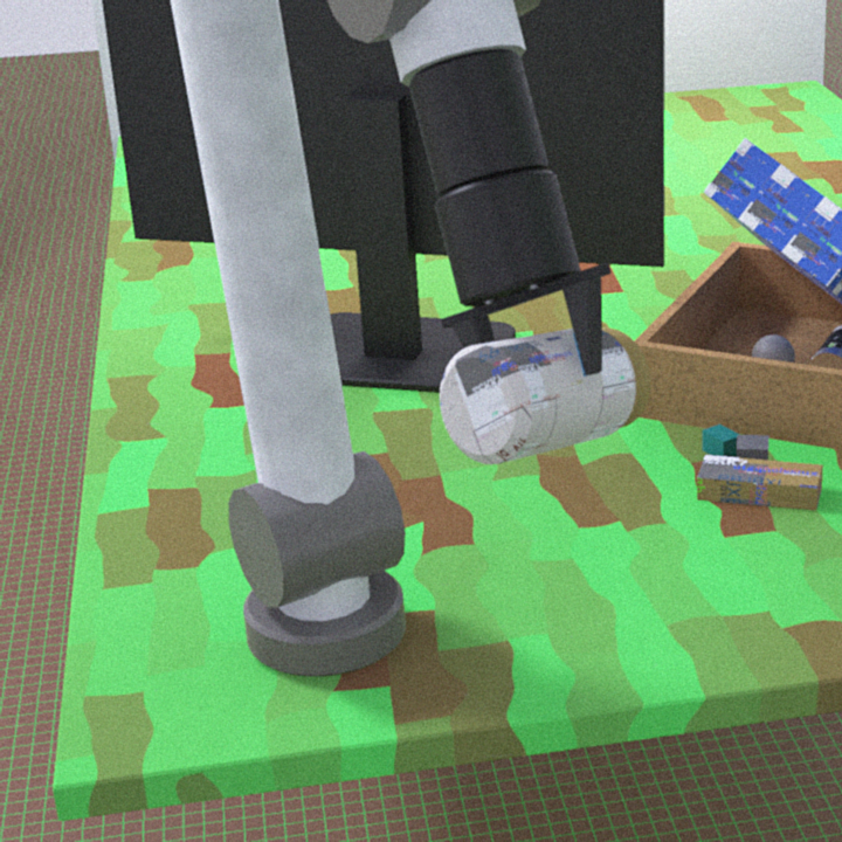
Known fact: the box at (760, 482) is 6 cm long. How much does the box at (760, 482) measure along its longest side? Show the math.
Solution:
Real size = 6.0 cm (from the question)
No estimate is needed, so the answer is 6.0 cm.
